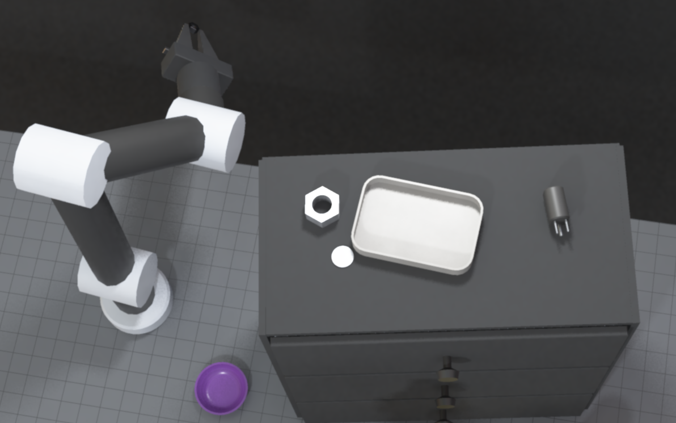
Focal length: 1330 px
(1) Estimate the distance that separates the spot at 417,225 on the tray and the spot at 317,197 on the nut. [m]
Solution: roughly 0.12 m
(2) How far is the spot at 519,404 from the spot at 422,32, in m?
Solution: roughly 0.62 m
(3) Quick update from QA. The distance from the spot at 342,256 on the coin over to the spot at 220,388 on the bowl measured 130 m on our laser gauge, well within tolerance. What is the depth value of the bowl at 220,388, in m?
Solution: roughly 2.03 m
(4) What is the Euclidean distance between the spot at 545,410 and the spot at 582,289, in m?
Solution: roughly 0.45 m
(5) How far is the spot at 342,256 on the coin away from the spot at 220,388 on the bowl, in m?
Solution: It looks closer to 0.55 m, so I'd double-check that 130 m.
